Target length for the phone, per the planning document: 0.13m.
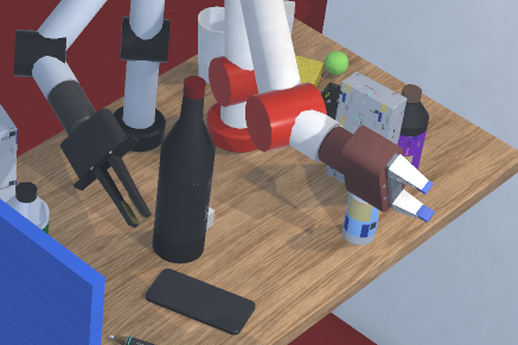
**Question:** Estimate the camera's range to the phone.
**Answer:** 2.39m.

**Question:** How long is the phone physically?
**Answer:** 0.15m.

